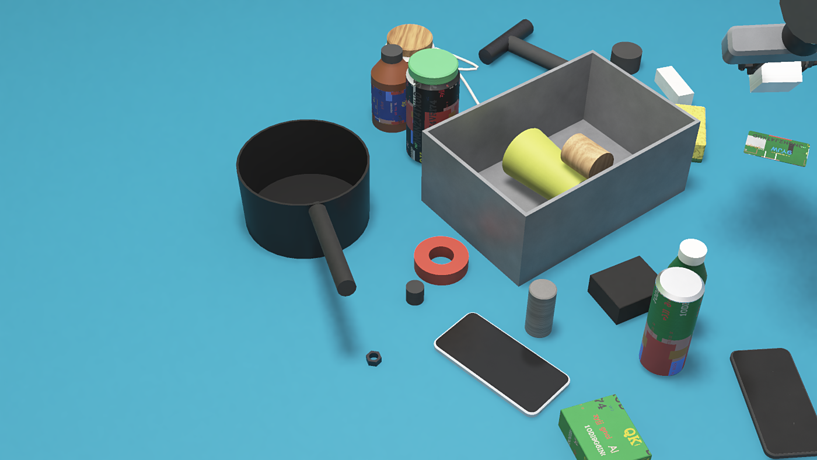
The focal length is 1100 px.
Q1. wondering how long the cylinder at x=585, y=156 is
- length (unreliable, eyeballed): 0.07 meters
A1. 0.06 meters

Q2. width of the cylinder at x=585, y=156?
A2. 0.04 meters

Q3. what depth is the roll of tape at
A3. 1.37 meters

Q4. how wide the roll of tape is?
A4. 0.07 meters

